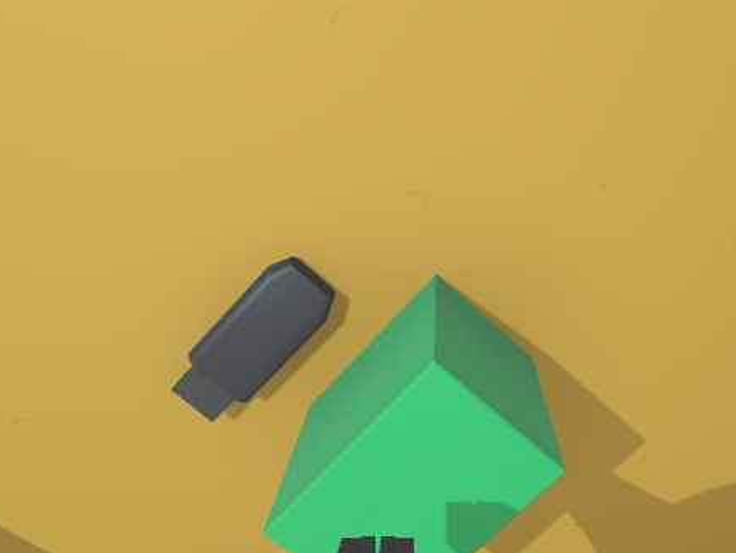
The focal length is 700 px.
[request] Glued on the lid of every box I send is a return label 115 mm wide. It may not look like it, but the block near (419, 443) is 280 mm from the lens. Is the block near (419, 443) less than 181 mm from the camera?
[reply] No.
